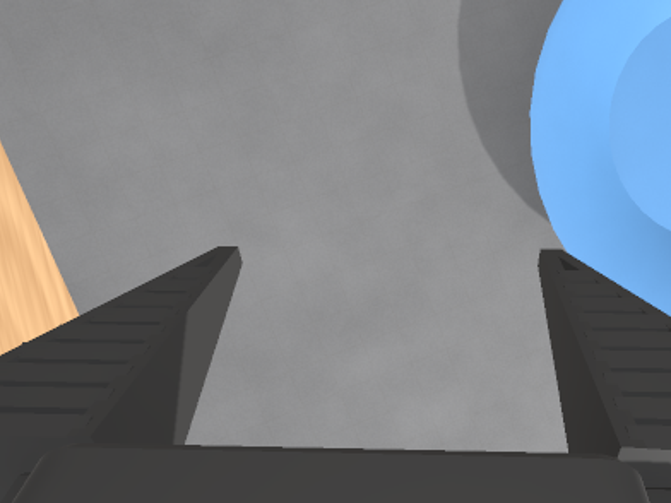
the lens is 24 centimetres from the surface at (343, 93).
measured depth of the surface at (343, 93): 24 centimetres.
